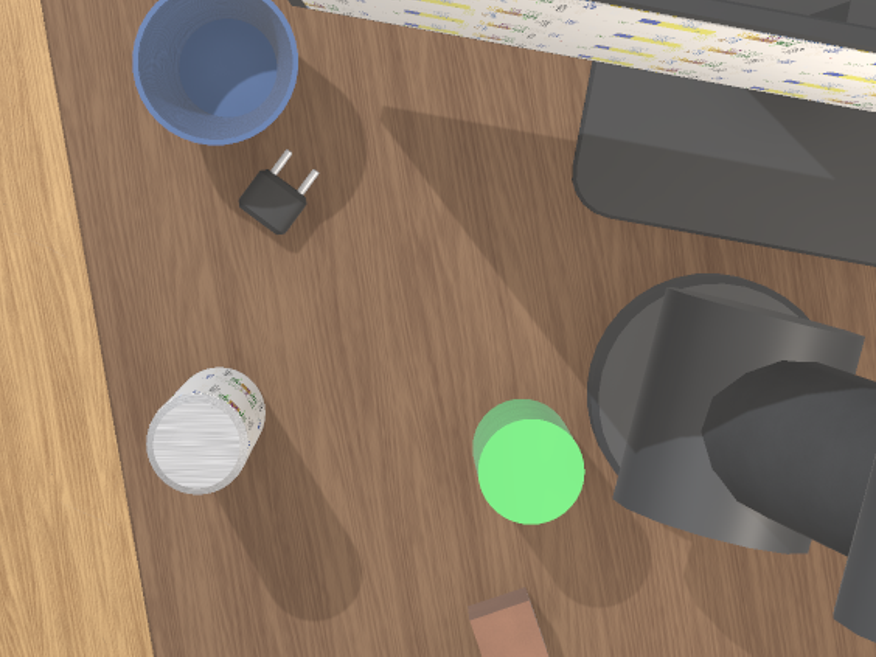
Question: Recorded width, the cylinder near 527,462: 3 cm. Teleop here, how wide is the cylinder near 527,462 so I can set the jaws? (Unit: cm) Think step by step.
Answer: Actual size = 3.0 cm (your figure)
So the width is 3.0 cm.
